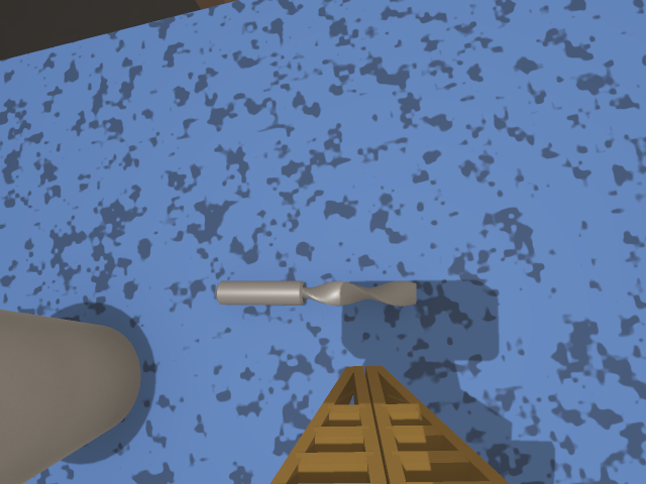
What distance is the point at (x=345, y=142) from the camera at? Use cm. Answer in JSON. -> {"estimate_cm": 20.5}
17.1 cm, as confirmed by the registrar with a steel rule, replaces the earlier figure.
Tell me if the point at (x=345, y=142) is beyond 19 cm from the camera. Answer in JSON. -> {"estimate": false}
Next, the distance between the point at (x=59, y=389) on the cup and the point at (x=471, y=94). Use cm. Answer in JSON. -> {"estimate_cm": 16.8}
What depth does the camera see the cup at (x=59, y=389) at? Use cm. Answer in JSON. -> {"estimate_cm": 12.1}
